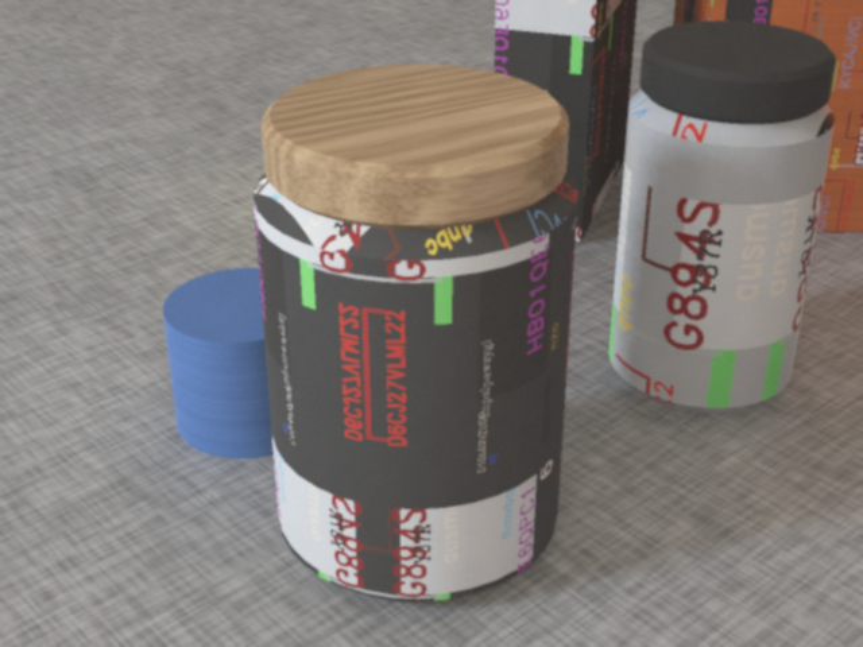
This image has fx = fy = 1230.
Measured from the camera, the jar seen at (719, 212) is 357 millimetres away.
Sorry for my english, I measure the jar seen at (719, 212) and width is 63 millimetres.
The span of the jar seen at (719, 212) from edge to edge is 63 millimetres.
